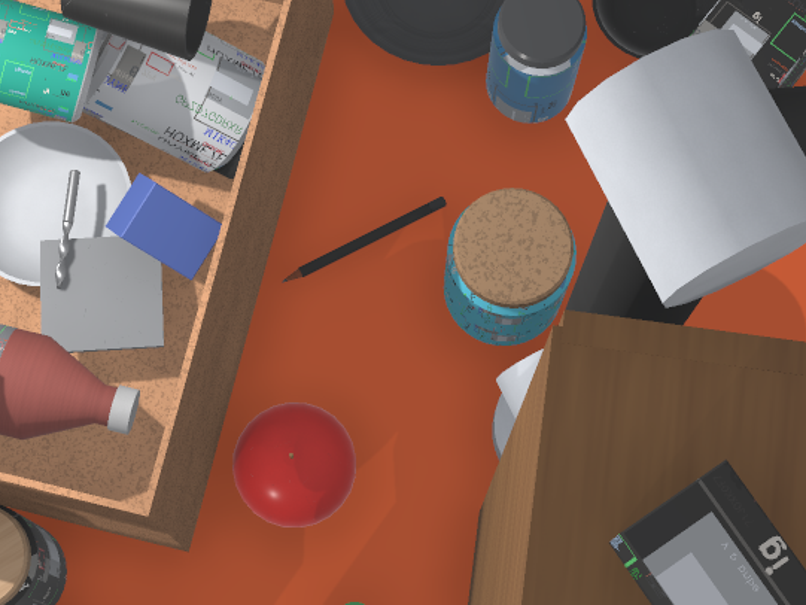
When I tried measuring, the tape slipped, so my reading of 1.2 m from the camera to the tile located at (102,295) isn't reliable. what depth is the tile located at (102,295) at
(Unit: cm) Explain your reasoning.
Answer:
Physical span: about 8.1 cm
Endpoints: (41, 296), (161, 292)
Span in the image = sqrt((161 - 41)^2 + (296 - 292)^2) = 120 px
Focal length: about 1880 px
Distance from the camera = focal length * physical span / span in the image = 1880 * 8.1 / 120 = 126.9 cm
